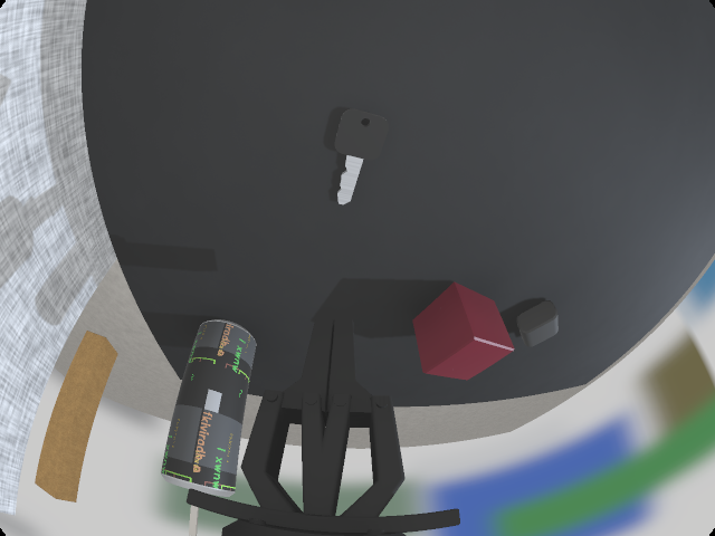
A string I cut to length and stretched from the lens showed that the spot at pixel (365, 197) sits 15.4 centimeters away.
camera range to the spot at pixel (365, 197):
15.4 centimeters
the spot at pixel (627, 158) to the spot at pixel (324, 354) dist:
25.4 centimeters
